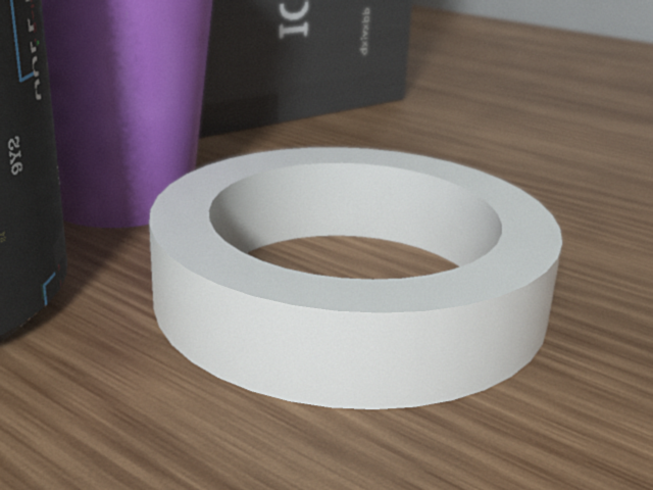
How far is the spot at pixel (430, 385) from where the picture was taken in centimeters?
about 18.2 centimetres
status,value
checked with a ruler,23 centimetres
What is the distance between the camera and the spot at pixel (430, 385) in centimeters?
23 centimetres
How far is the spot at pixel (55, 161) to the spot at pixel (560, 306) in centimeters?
about 17.4 centimetres
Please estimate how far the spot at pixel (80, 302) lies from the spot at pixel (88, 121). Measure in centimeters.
about 7.1 centimetres
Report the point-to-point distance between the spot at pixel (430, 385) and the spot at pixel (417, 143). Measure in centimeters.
about 23.5 centimetres
